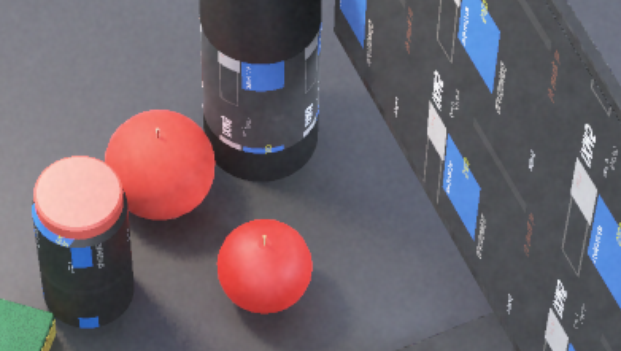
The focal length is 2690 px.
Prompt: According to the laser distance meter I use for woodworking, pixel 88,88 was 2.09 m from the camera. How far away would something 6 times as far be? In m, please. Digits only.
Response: 12.54

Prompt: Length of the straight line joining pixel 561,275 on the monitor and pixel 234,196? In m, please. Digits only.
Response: 0.44

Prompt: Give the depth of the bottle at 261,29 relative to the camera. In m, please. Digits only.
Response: 1.88

